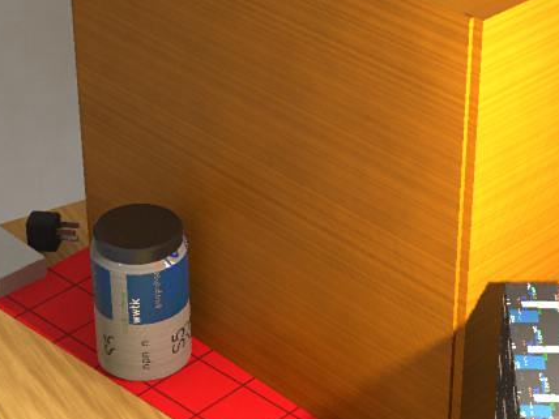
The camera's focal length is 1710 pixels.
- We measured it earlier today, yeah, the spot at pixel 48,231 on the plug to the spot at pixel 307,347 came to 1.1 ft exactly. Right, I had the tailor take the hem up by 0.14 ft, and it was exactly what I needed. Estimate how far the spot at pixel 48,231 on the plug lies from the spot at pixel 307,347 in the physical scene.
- 1.1 ft
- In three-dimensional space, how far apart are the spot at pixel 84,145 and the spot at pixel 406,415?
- 1.3 ft
